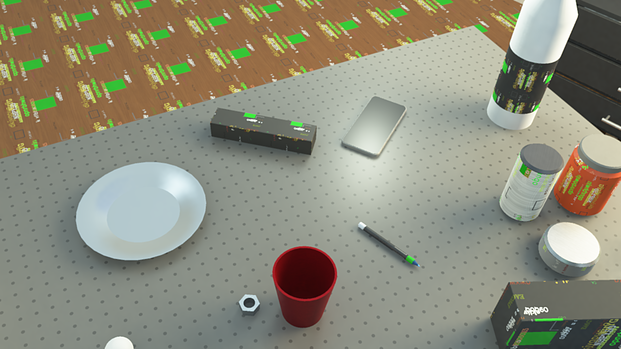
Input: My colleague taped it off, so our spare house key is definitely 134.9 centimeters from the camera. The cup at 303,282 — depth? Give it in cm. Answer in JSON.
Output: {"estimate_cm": 84.5}
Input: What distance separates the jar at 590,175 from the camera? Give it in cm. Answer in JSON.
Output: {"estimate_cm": 91.6}
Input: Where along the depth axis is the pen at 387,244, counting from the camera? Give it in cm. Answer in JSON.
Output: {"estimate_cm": 91.6}
